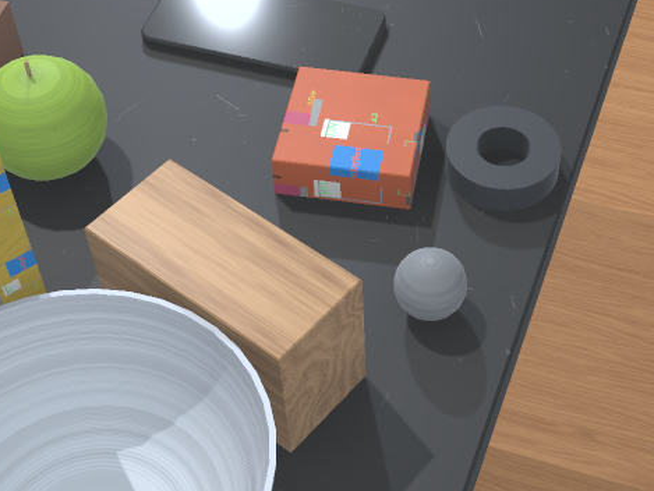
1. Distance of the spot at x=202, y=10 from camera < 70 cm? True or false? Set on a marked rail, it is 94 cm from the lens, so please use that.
false
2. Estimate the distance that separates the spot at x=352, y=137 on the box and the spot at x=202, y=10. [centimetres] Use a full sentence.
The spot at x=352, y=137 on the box and the spot at x=202, y=10 are 18 cm apart.
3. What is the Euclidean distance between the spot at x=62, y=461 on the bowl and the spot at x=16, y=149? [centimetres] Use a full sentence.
The spot at x=62, y=461 on the bowl and the spot at x=16, y=149 are 20 cm apart.
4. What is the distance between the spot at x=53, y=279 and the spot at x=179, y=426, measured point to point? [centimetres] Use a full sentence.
In the real scene, the spot at x=53, y=279 and the spot at x=179, y=426 are separated by 15 cm, point to point.
